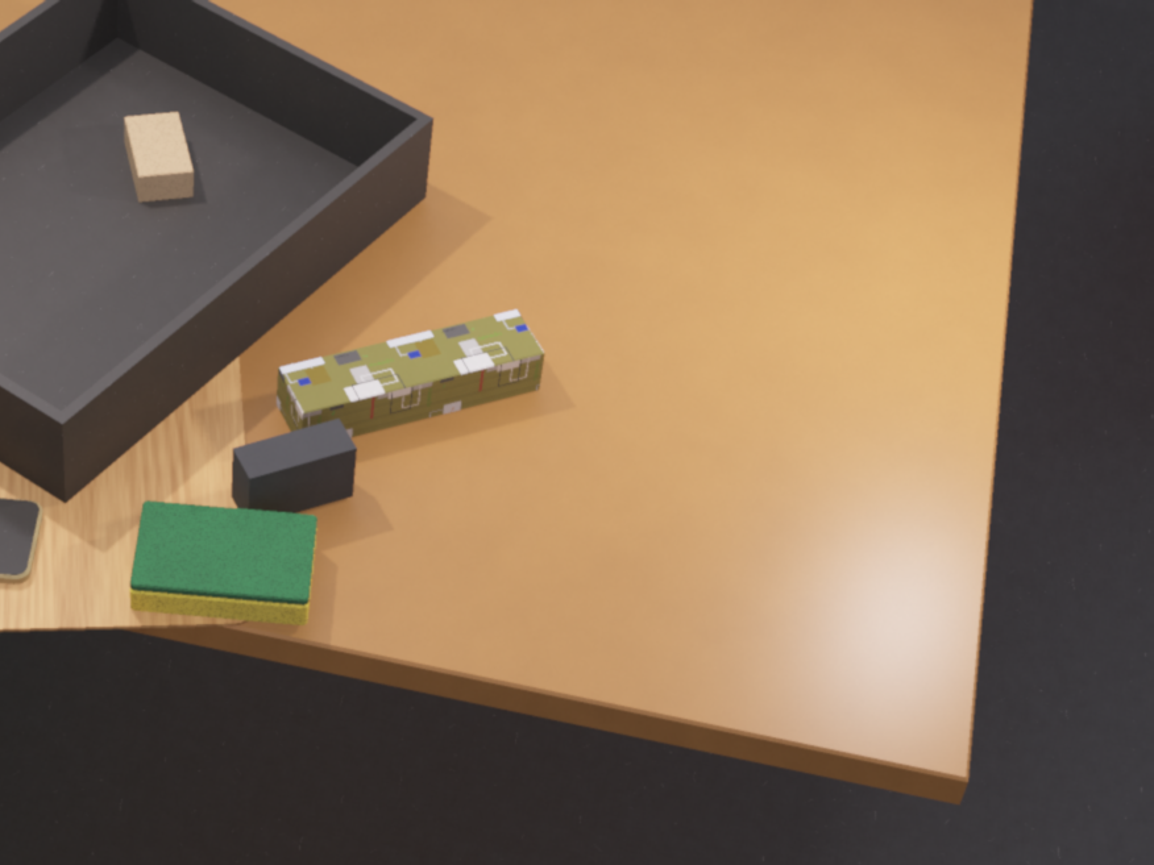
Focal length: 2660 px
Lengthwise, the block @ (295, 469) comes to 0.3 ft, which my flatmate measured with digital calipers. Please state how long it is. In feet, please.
0.3
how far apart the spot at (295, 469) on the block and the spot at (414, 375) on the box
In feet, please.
0.5
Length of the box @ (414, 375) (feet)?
0.7
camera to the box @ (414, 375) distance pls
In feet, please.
6.4
